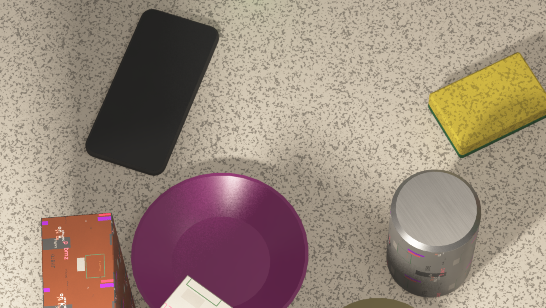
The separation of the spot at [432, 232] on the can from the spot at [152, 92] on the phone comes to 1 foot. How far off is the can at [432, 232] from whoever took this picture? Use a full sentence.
Relative to the camera, the can at [432, 232] sits at a depth of 4.7 feet.

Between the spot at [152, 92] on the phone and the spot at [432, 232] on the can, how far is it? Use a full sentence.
The Euclidean distance from the spot at [432, 232] on the can to the spot at [152, 92] on the phone measures 1 foot.

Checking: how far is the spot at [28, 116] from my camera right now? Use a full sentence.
Along the camera's viewing axis, the spot at [28, 116] is 5.2 feet out.

